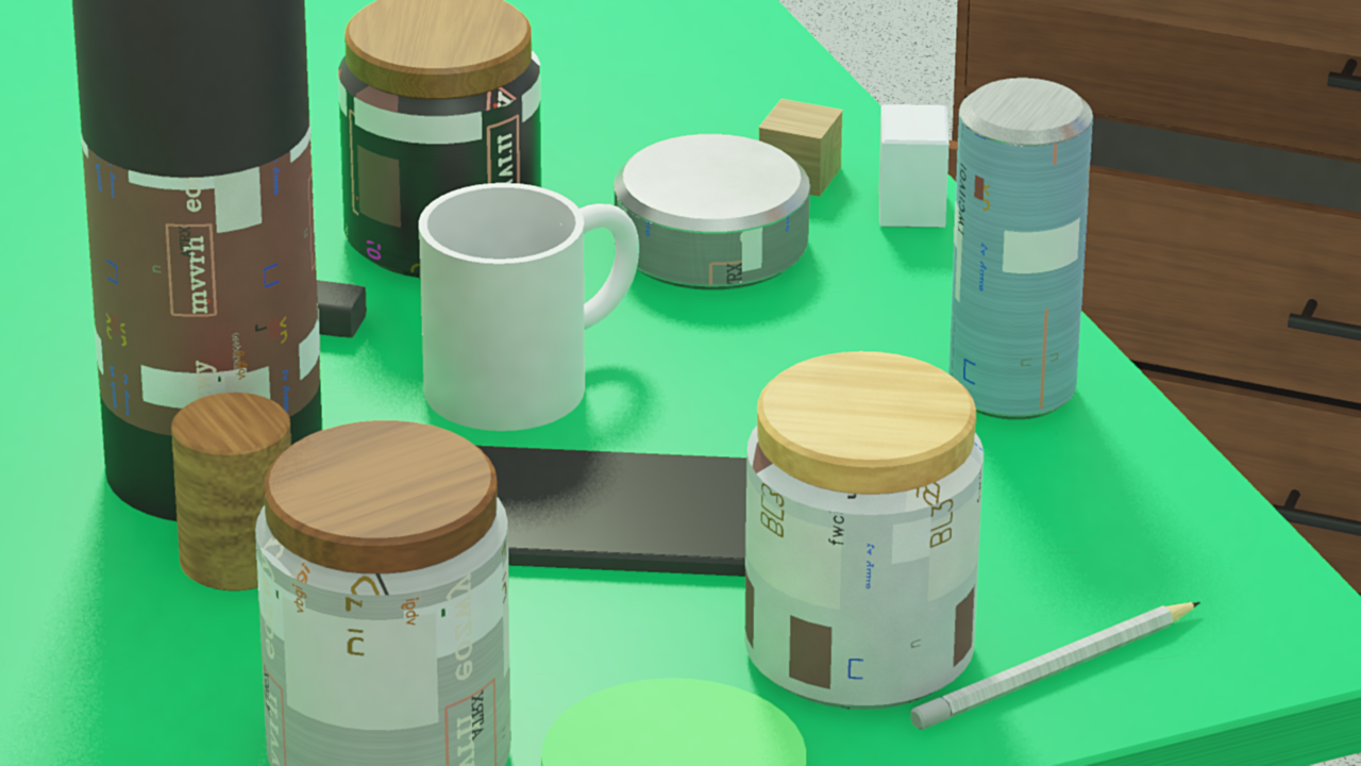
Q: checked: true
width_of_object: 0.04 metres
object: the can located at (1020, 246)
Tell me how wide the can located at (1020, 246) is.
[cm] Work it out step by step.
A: True span ≈ 4.0 cm, as given
Answer: 4.0 cm
